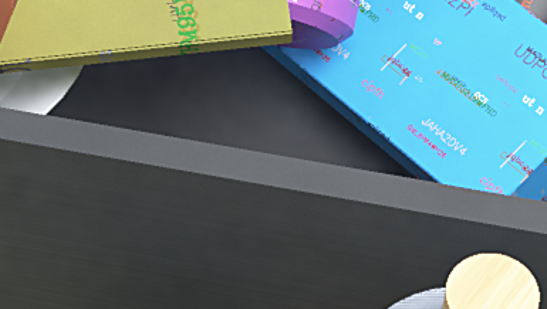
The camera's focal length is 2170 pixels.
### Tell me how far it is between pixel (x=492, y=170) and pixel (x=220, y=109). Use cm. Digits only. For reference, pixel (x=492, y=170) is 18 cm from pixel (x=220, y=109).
18

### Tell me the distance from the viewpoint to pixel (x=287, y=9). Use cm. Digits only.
109

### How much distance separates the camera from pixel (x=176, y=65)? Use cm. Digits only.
127

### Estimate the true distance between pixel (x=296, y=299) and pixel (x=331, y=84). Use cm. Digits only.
21

